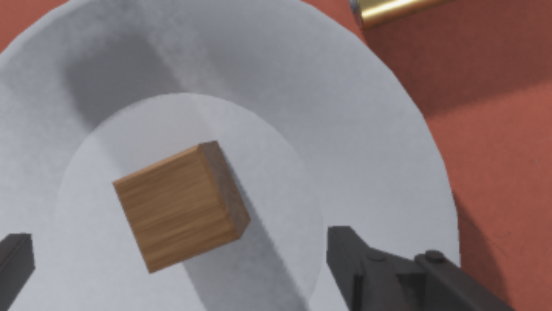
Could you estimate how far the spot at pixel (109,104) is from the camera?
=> 18.4 cm
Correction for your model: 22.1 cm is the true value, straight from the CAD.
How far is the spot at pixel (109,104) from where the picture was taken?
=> 22.1 cm
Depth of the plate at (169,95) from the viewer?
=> 22.1 cm
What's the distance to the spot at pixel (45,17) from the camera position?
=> 20 cm
